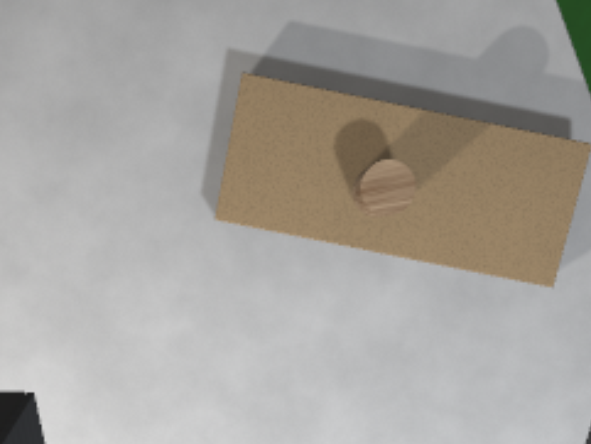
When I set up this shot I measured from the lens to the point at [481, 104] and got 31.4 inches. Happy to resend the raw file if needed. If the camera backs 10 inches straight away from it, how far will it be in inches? 41.4 inches.
